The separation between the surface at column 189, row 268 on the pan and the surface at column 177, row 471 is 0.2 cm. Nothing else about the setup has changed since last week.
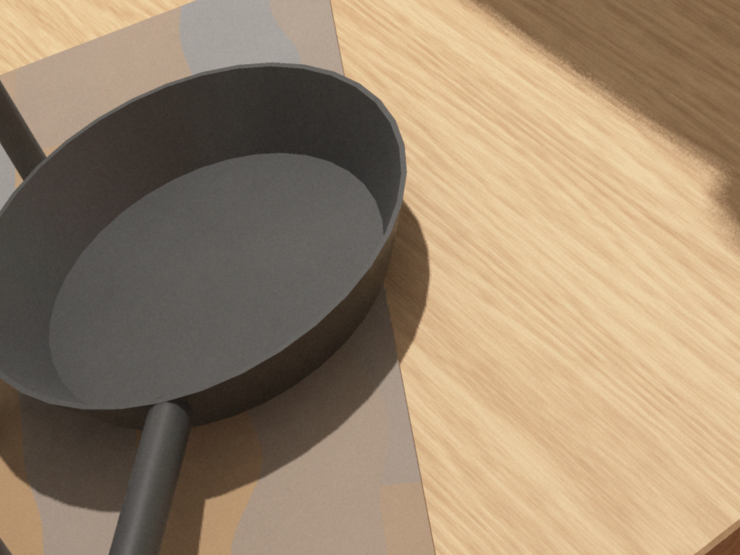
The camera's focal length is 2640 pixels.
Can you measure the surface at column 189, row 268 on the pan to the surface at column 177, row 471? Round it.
I think there's been a mix-up: it looks like 0.2 m, not 0.2 cm.
